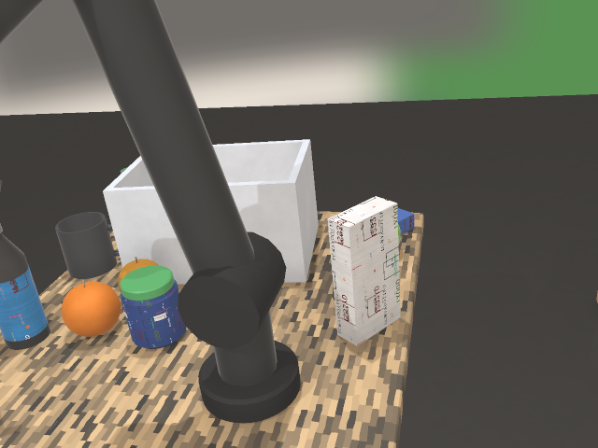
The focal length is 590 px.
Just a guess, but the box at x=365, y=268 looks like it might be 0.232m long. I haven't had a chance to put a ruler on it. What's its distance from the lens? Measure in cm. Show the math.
Physical size ≈ 18.4 cm
Edges: (362, 203), (366, 339)
Size in the image = √((366 − 362)² + (339 − 203)²) = 136 px
Depth = focal length × physical size ÷ size in the image = 590 × 18.4 ÷ 136 = 79.8 cm
